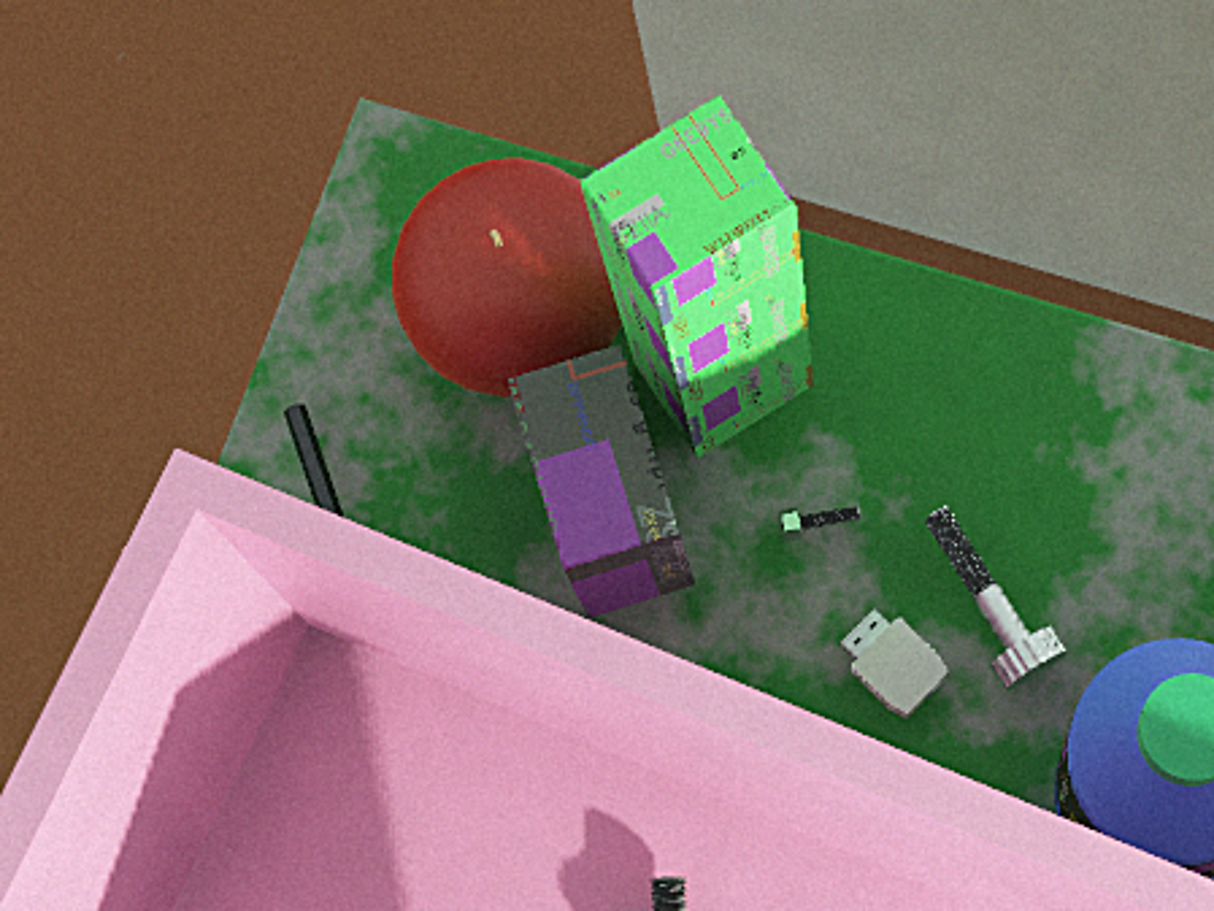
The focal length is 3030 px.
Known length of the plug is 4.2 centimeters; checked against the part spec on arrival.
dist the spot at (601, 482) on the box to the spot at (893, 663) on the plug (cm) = 15.6
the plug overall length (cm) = 4.2
